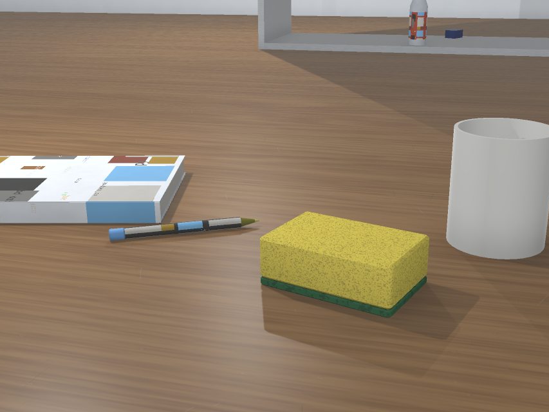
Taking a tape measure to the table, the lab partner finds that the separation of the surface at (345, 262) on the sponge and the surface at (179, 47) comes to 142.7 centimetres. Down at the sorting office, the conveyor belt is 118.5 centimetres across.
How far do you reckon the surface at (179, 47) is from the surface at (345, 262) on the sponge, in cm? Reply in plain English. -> A string stretched from the surface at (345, 262) on the sponge to the surface at (179, 47) would measure 142.7 centimetres.
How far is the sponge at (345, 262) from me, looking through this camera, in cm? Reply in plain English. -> The sponge at (345, 262) has a depth from the camera of 44 centimetres.
